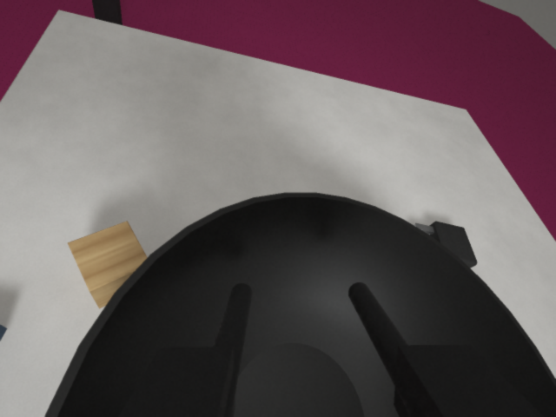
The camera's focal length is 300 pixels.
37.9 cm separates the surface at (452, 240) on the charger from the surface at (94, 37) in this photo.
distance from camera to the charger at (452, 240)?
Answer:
approx. 26.1 cm
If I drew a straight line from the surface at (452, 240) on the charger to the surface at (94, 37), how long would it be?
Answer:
37.9 cm
